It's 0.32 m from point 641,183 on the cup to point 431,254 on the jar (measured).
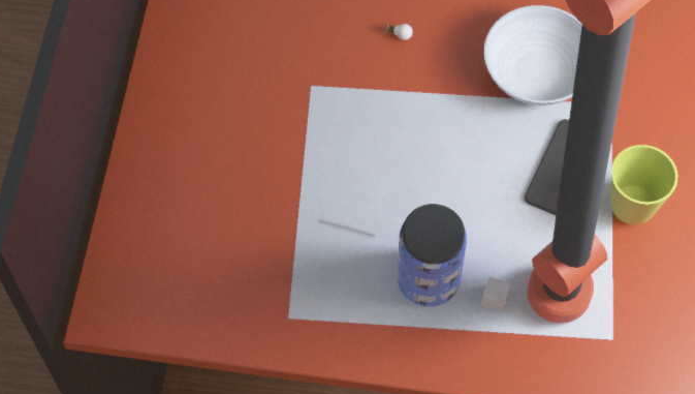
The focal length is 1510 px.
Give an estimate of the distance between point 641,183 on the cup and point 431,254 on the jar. 0.32 m.
